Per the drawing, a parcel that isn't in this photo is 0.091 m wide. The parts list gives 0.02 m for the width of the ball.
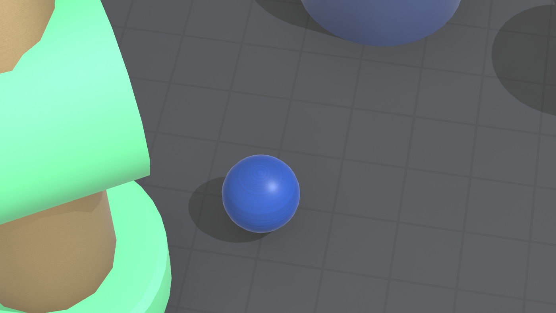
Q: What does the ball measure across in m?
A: 0.02 m
